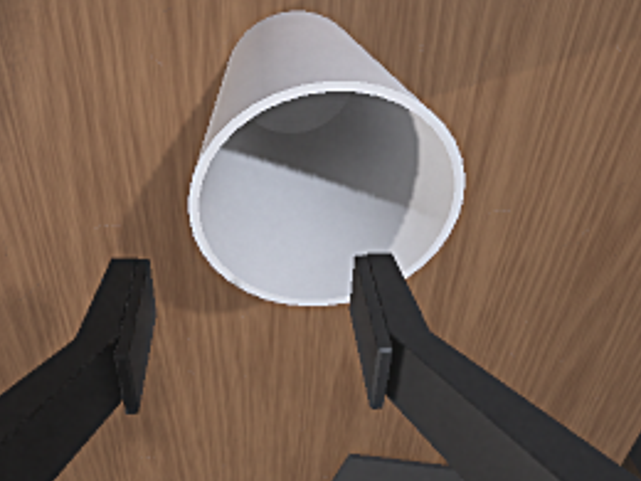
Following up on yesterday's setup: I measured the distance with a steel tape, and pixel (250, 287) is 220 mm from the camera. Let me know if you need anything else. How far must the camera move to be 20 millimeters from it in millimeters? 200
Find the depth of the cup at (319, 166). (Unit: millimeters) 279
